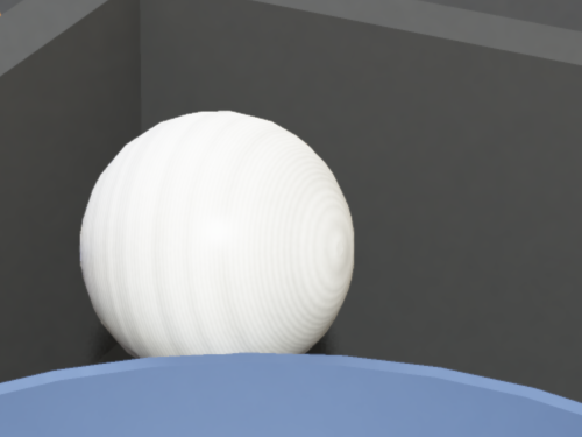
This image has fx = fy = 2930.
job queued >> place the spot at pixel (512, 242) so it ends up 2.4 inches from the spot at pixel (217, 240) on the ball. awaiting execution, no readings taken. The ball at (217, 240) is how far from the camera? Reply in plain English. It's 17.2 inches away.
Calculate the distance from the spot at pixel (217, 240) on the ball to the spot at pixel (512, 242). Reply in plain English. Just about 4.1 inches.
